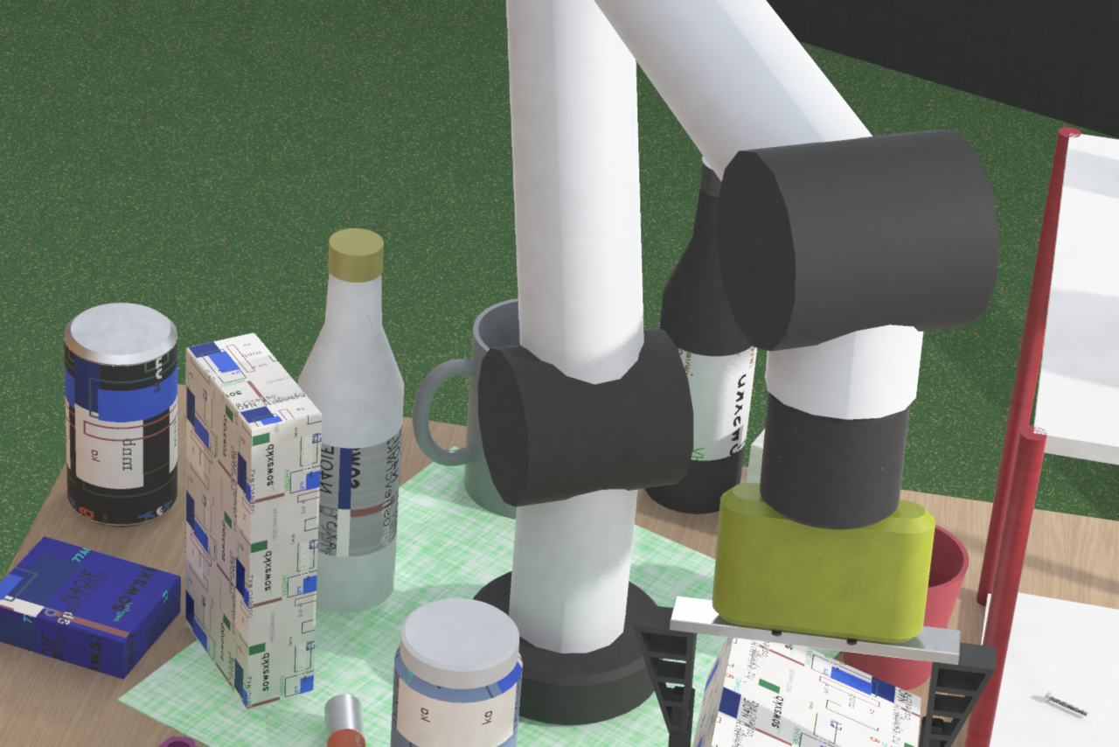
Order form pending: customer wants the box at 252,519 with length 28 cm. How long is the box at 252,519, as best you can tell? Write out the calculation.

Depth ≈ 167.6 cm
Opposite edges: (253, 333), (253, 708)
Span in the image = 708 - 333 = 375 px
Focal length ≈ 3060 px
Physical span = depth × span in the image / focal length = 167.6 × 375 / 3060 = 20.5 cm
